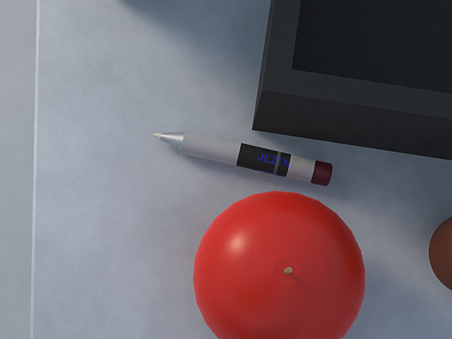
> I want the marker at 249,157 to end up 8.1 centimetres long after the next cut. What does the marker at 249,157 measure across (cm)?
1.2 centimetres
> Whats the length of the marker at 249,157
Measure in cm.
9.6 centimetres
